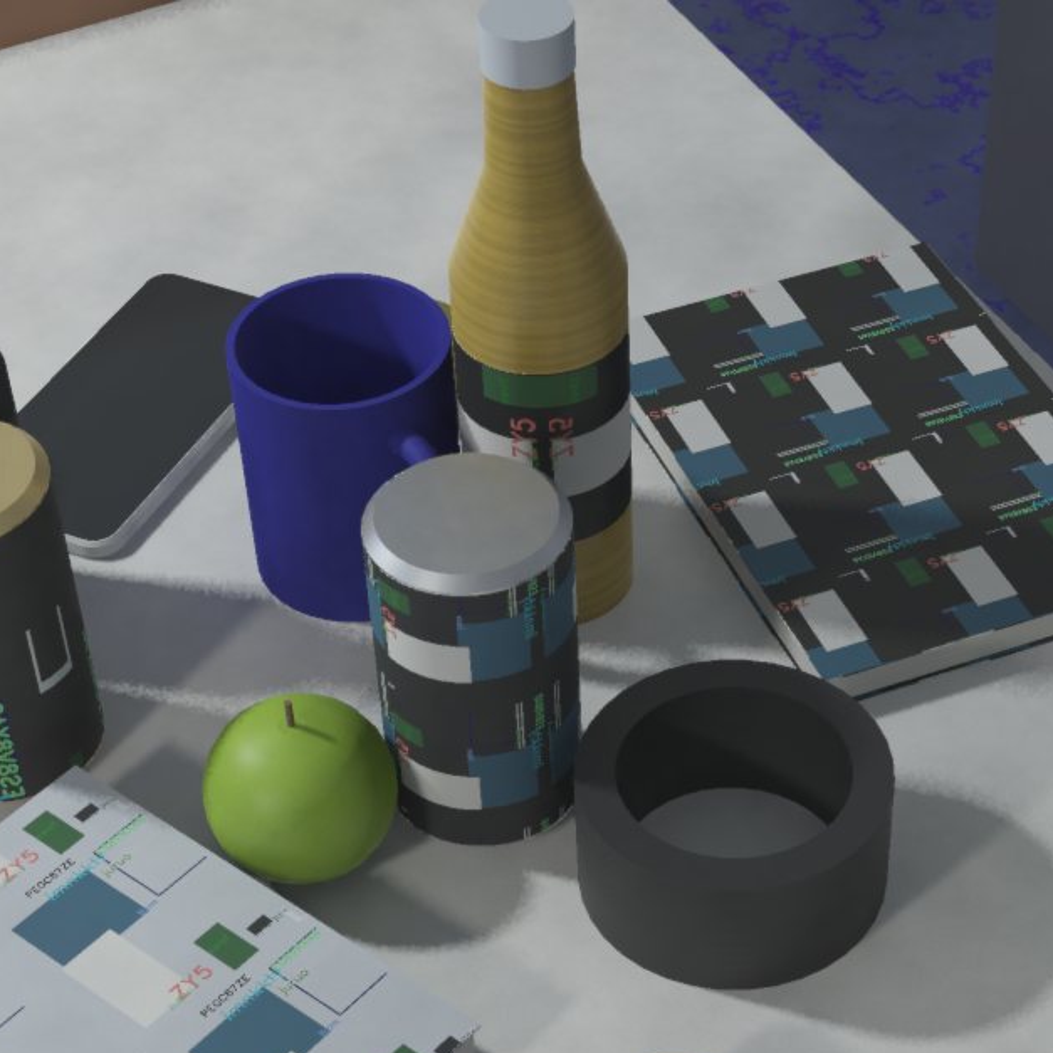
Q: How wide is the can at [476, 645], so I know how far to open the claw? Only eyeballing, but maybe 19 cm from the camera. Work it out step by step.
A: Depth ~ 87.0 cm
Edge pixels: (374, 654), (576, 646)
Size in pixels = sqrt((576 - 374)**2 + (654 - 646)**2) = 202 px
Focal length ~ 2750 px
Actual size = depth * size in pixels / focal length = 87.0 * 202 / 2750 = 6.4 cm
